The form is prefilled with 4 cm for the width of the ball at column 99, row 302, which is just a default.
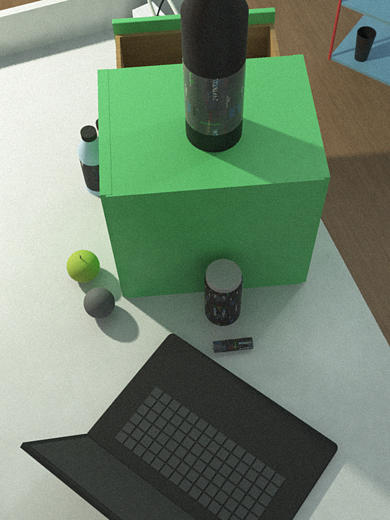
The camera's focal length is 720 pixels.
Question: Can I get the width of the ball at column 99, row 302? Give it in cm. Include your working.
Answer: Distance ~ 129.0 cm
Endpoints: (88, 314), (110, 292)
Size in pixels = sqrt((110 - 88)**2 + (314 - 292)**2) = 31 px
Actual size = distance * size in pixels / focal length = 129.0 * 31 / 720 = 5.6 cm
